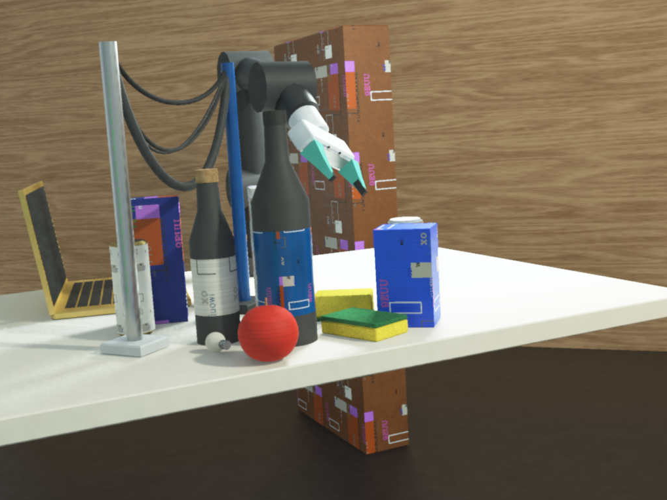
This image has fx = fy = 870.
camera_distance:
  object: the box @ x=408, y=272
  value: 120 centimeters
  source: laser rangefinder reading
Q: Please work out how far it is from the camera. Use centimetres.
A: 120 centimeters
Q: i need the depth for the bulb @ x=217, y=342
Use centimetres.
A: roughly 112.1 centimeters
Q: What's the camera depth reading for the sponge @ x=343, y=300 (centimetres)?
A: roughly 127.5 centimeters
